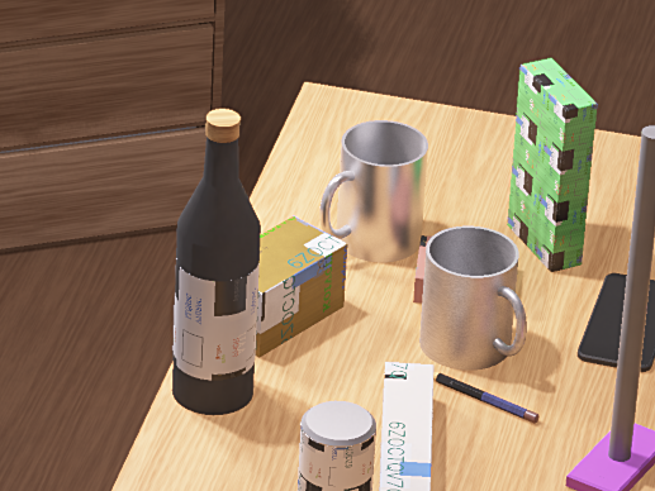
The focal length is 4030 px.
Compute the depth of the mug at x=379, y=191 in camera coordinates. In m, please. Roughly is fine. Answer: 3.9 metres
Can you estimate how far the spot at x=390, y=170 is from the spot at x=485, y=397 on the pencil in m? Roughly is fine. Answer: 0.3 metres
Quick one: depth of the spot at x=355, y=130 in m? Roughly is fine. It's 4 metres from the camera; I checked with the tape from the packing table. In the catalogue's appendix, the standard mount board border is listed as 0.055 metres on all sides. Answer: 4 metres
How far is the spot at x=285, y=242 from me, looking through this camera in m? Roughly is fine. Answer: 3.9 metres
